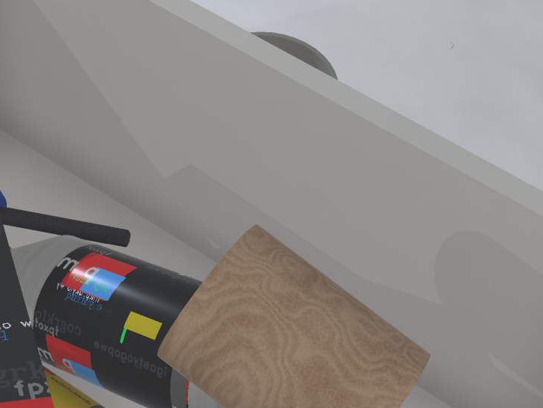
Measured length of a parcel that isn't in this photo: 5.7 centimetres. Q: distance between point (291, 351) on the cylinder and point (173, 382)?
8.9 centimetres.

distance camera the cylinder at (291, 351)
38.9 centimetres.

